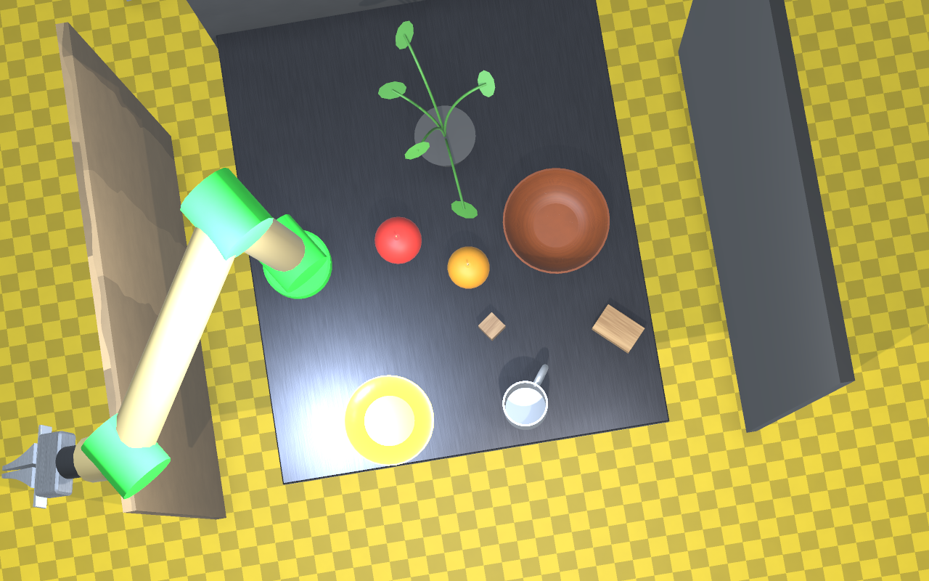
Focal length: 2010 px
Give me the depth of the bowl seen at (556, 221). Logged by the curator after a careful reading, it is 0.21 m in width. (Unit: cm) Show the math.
Actual size ≈ 21.0 cm, as given
Edge pixels: (503, 220), (609, 220)
Size in pixels = 609 − 503 = 106 px
Distance from the camera = focal length × actual size ÷ size in pixels = 2010 × 21.0 ÷ 106 = 398.2 cm
